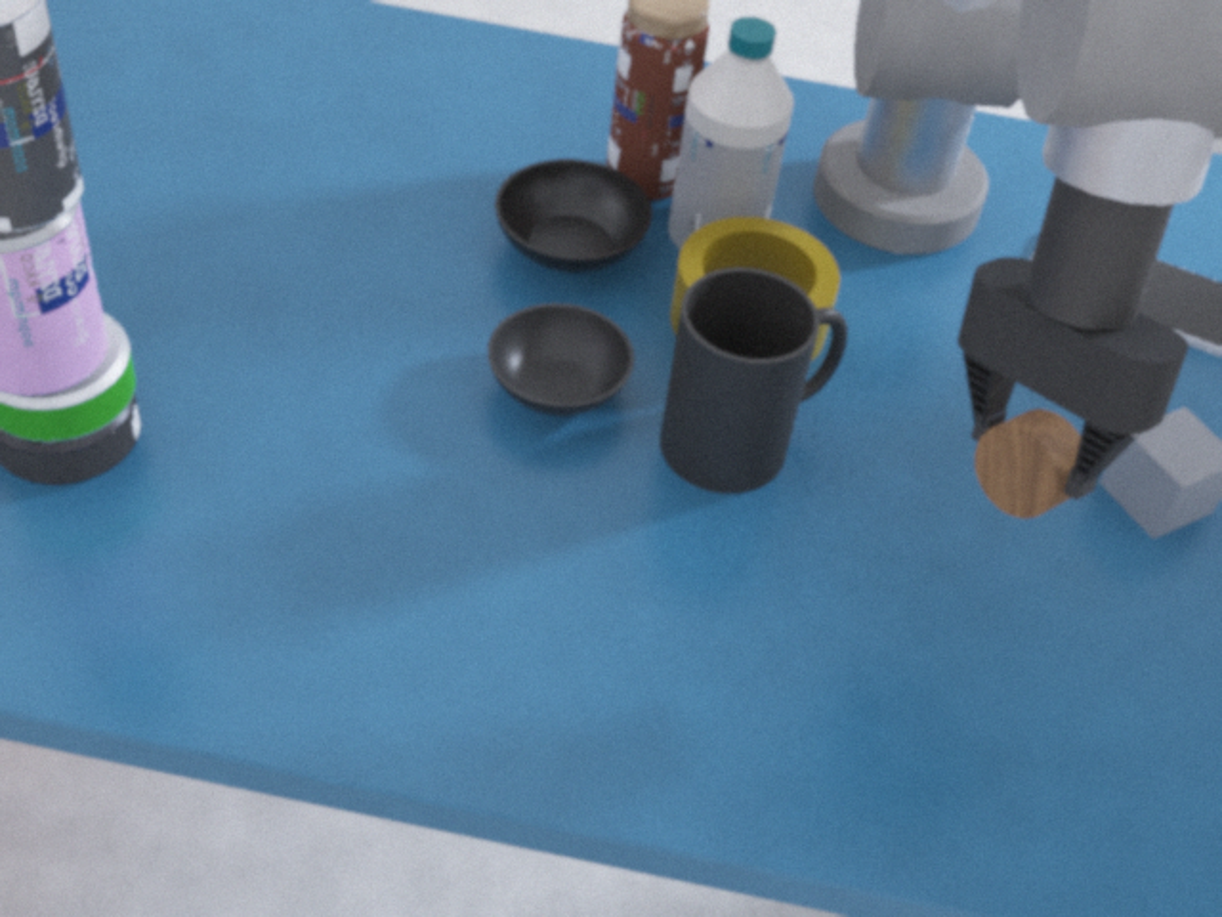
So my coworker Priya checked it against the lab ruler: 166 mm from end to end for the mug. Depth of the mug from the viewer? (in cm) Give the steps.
Physical span ≈ 16.6 cm (from the question)
Opposite edges: (686, 481), (786, 279)
Span in the image = √((786 − 686)² + (481 − 279)²) = 225 px
Focal length ≈ 1540 px
Distance = focal length × physical span / span in the image = 1540 × 16.6 / 225 = 113.6 cm
